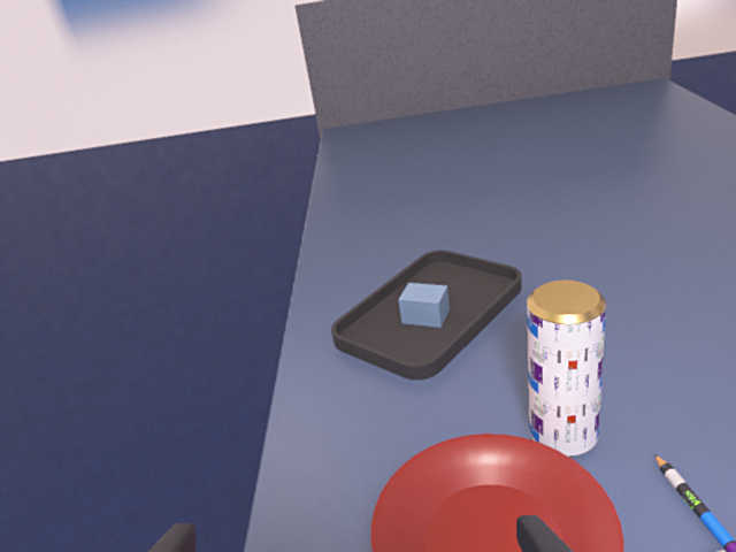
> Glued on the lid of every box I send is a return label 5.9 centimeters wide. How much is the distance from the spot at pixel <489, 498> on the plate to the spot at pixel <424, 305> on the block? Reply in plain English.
Between the spot at pixel <489, 498> on the plate and the spot at pixel <424, 305> on the block, the distance is 23.1 centimeters.
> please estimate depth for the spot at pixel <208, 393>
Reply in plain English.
Seen from the camera, the spot at pixel <208, 393> lies at a depth of 198.7 centimeters.
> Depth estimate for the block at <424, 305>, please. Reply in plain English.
The camera sees the block at <424, 305> at a depth of 63.8 centimeters.
